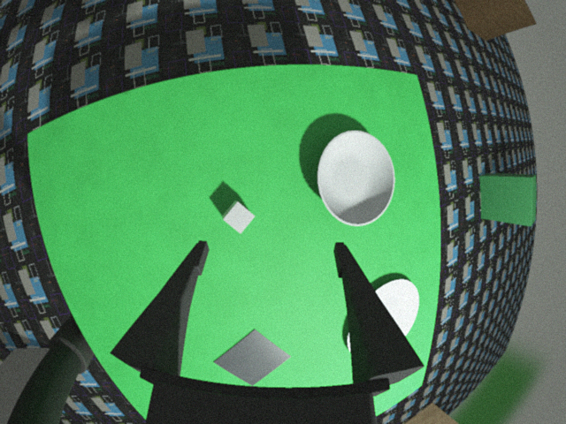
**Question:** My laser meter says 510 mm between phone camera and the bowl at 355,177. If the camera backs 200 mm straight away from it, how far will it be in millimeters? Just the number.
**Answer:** 710

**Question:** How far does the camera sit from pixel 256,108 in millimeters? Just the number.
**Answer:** 433

